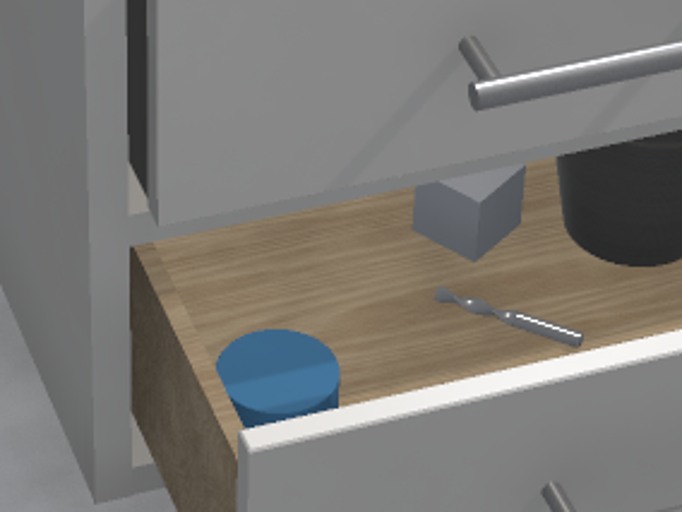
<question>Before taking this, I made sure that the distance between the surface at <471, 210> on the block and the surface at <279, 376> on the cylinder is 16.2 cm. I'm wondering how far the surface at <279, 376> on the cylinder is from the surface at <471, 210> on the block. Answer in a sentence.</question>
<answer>It comes to 16.2 cm.</answer>
